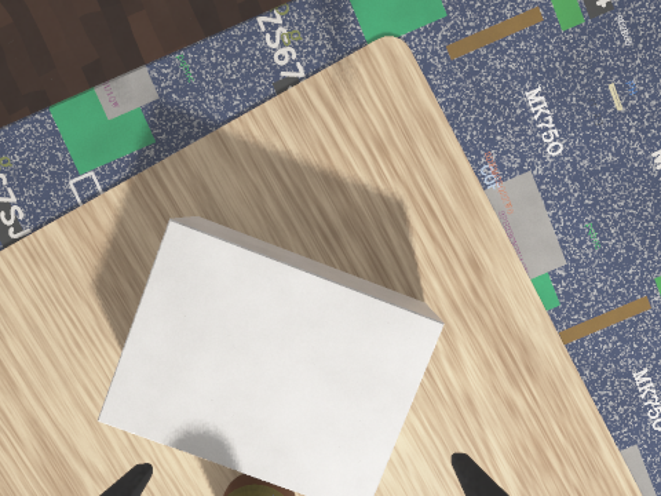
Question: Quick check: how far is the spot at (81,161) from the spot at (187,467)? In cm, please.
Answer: about 17.8 cm

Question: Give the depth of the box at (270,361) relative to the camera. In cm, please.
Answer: about 23 cm

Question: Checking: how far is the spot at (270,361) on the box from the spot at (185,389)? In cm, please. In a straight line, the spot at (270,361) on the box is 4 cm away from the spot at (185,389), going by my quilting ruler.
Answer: 4 cm

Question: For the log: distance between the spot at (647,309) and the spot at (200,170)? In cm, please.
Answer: about 25.3 cm

